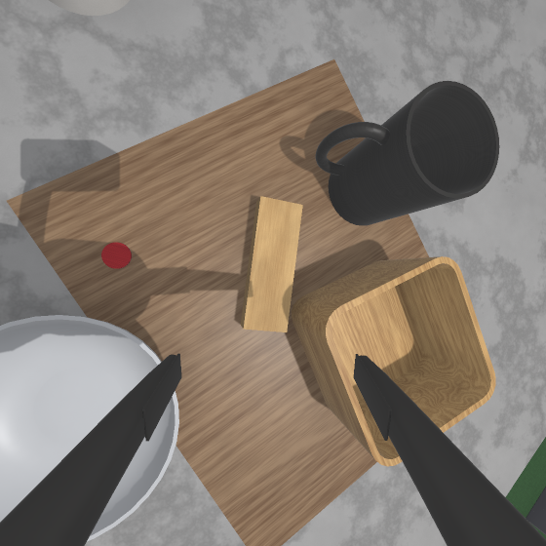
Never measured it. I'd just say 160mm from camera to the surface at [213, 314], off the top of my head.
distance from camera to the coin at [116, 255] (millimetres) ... 229
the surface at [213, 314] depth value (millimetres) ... 251
